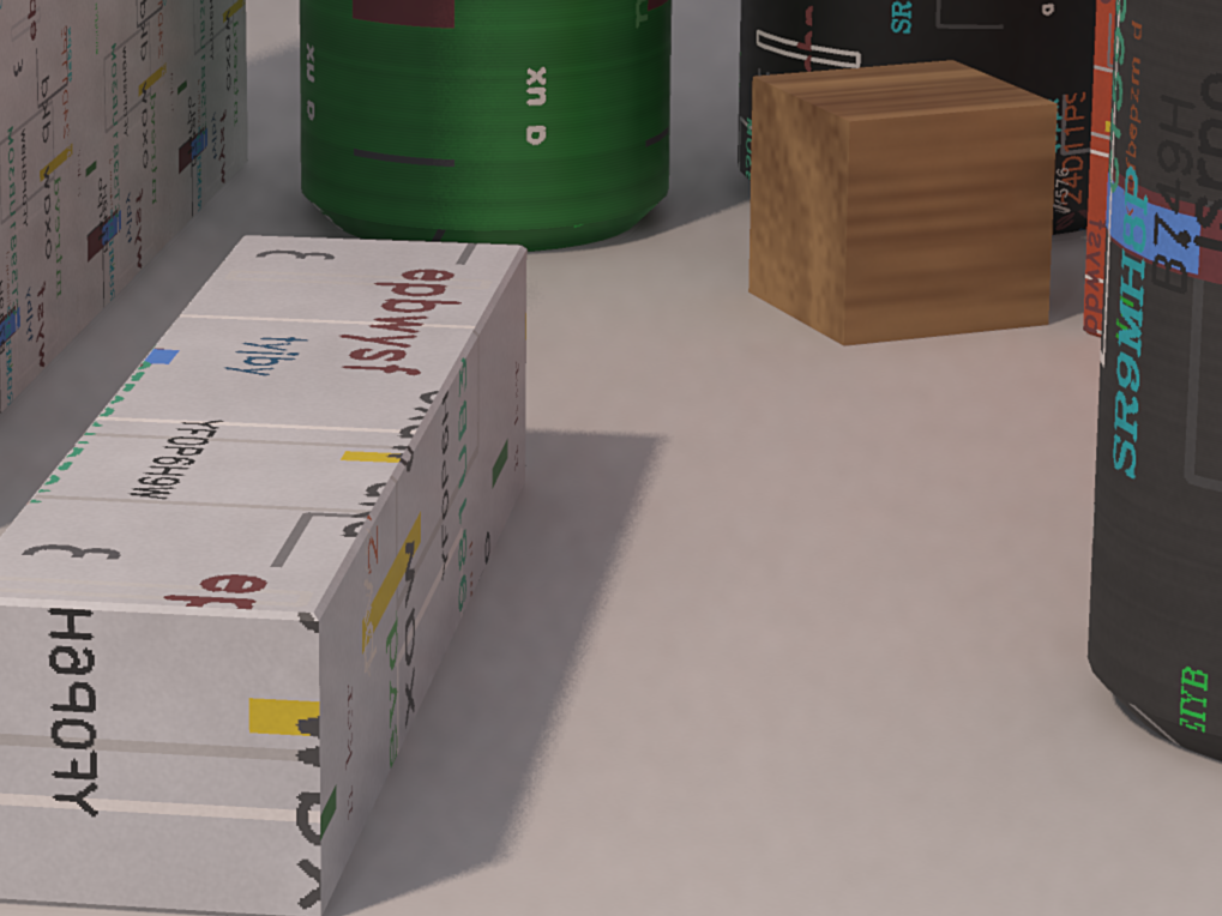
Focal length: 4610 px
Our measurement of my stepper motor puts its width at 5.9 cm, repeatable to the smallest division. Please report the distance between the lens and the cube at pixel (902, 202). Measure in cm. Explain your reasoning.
True size ≈ 5.7 cm
Edges: (751, 200), (1052, 206)
Size in the image = sqrt((1052 - 751)^2 + (206 - 200)^2) = 301 px
Distance = focal length * true size / size in the image = 4610 * 5.7 / 301 = 87.3 cm
